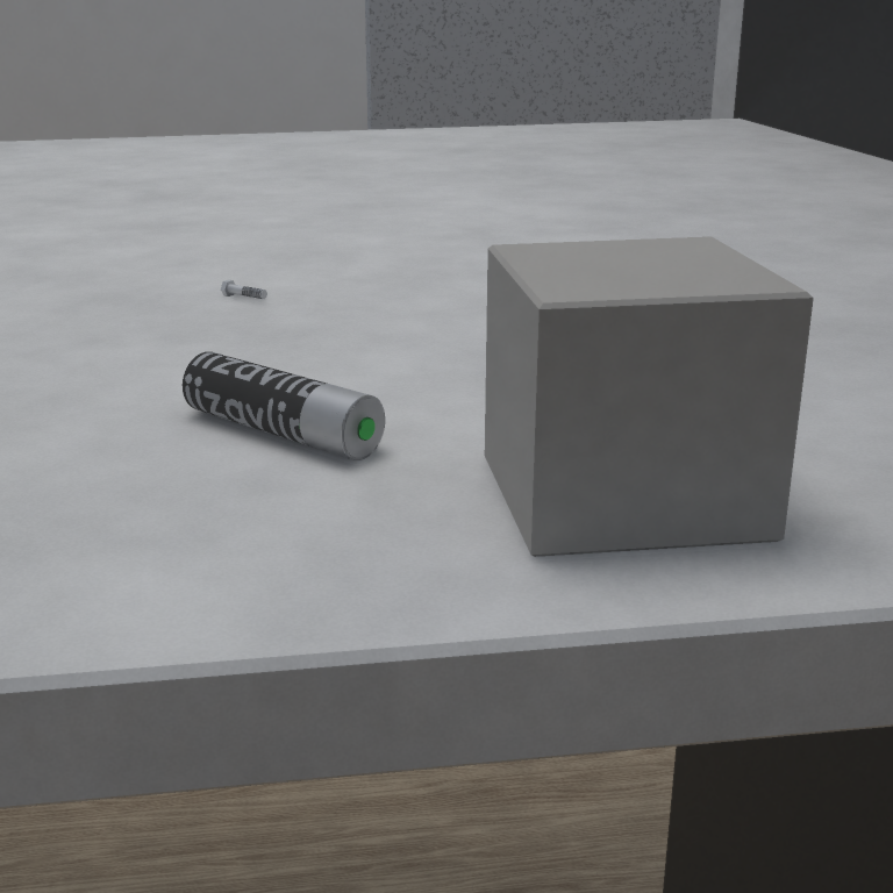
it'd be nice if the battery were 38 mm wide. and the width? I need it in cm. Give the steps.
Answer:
Distance from the camera: about 32.9 cm
Edge pixels: (274, 433), (292, 375)
Apparent span = sqrt((292 - 274)^2 + (433 - 375)^2) = 61 px
Focal length: about 1180 px
True span = distance from the camera * apparent span / focal length = 32.9 * 61 / 1180 = 1.7 cm
